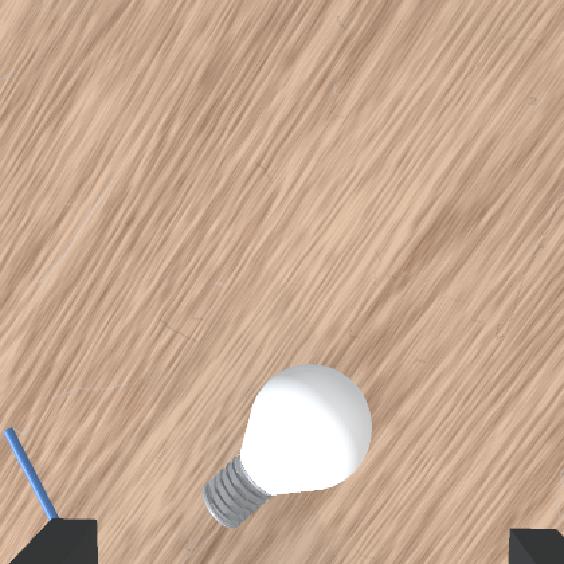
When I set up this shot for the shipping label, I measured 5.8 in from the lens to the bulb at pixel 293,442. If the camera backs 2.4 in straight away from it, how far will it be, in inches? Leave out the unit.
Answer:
8.2
